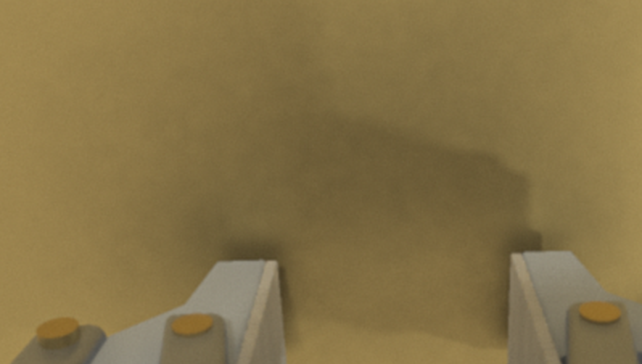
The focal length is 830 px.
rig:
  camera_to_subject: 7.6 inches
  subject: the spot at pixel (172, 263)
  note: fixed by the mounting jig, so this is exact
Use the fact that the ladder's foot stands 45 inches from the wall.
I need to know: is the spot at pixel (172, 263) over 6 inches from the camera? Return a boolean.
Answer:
True
